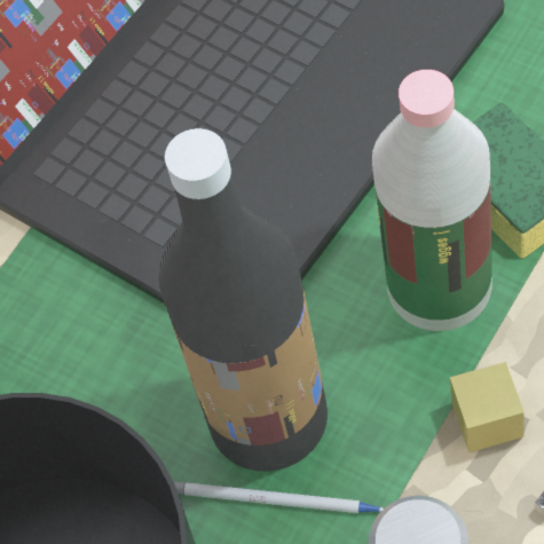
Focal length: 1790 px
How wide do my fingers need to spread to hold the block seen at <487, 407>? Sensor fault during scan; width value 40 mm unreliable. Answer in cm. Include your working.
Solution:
Depth ≈ 108.8 cm
Edges: (456, 415), (518, 398)
Apparent size = sqrt((518 - 456)^2 + (415 - 398)^2) = 64 px
Real size = depth * apparent size / focal length = 108.8 * 64 / 1790 = 3.9 cm
